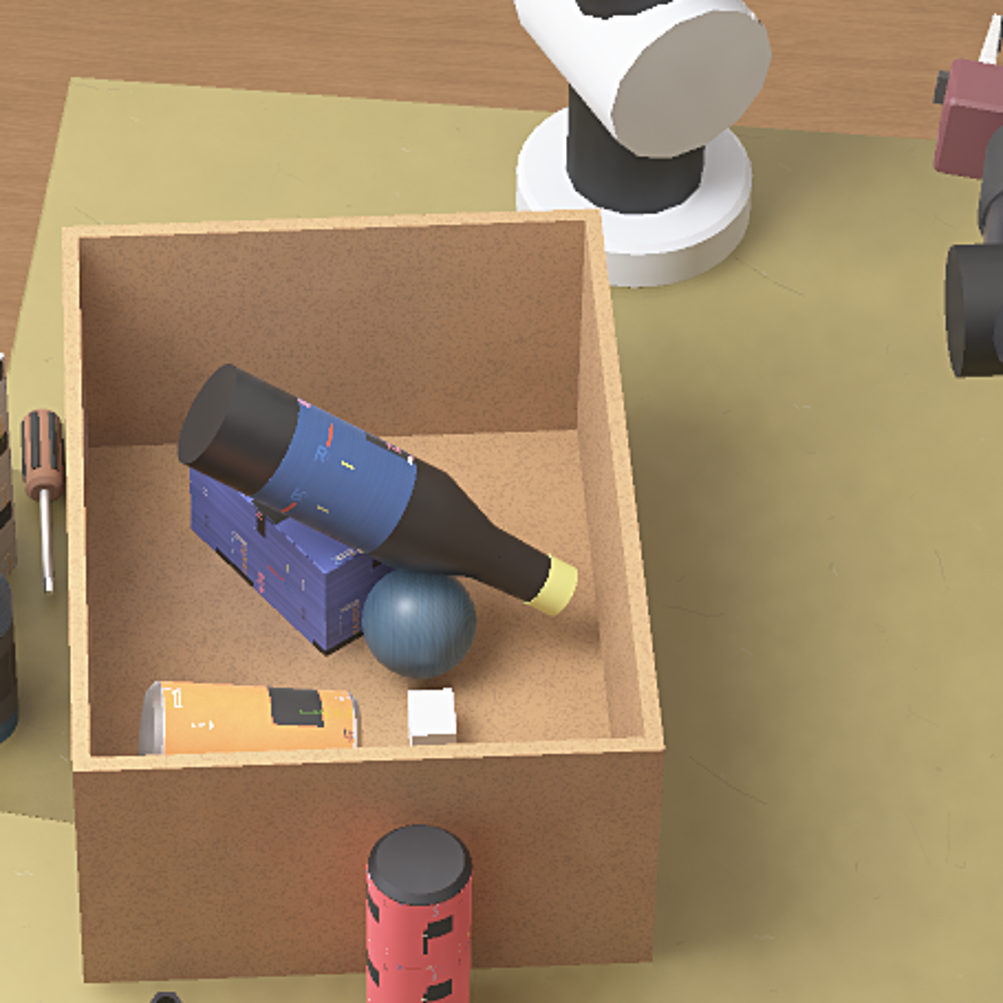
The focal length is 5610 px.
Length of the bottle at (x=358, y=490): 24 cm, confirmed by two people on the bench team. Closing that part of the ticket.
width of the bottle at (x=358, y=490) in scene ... 6 cm
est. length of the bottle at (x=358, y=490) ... 24 cm
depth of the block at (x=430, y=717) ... 308 cm
